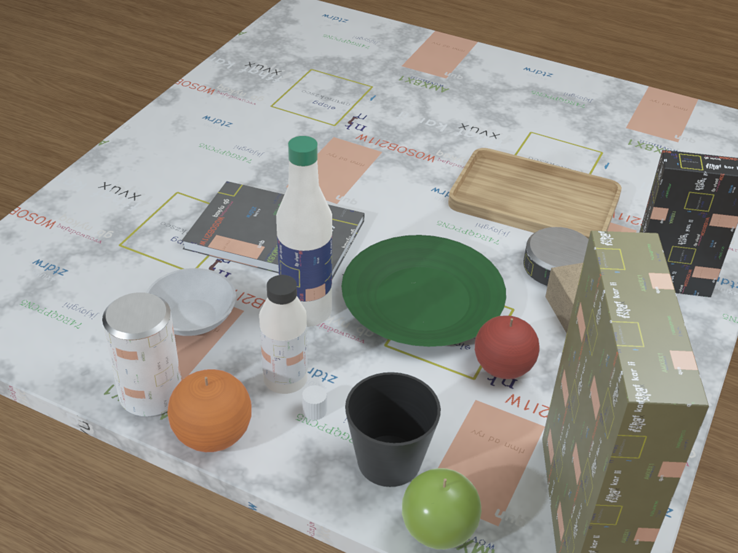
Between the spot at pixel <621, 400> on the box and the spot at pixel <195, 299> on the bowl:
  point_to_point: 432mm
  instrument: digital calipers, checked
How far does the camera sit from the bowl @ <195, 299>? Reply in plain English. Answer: The depth at the bowl @ <195, 299> is 836mm.
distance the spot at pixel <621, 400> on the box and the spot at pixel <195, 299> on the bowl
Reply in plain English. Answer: The Euclidean distance from the spot at pixel <621, 400> on the box to the spot at pixel <195, 299> on the bowl measures 432mm.
